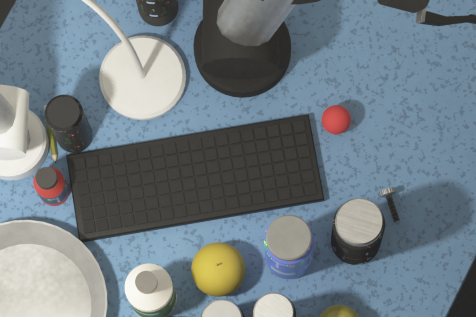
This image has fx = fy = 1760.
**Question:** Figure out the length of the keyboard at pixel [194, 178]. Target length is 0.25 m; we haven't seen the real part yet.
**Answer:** approx. 0.36 m

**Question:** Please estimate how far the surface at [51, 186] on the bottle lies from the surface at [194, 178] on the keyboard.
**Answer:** approx. 0.21 m

